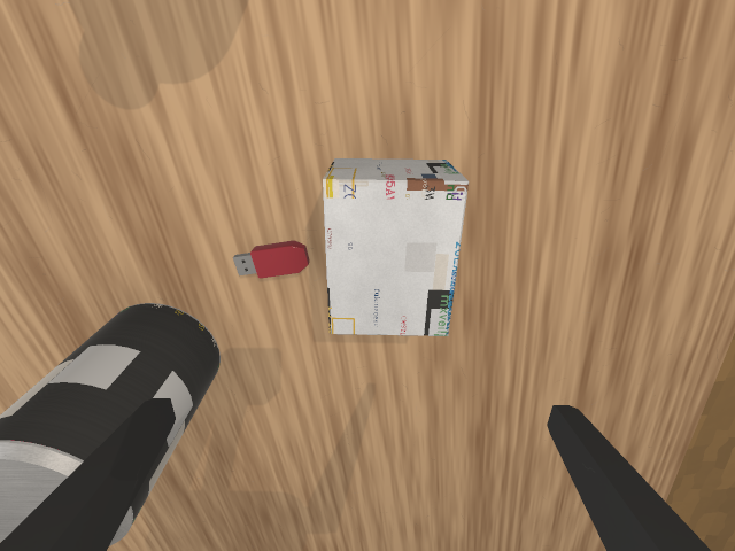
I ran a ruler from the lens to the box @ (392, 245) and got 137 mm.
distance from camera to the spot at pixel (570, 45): 147 mm
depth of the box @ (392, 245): 137 mm
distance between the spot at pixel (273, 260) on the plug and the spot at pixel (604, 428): 238 mm
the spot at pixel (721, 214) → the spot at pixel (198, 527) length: 408 mm
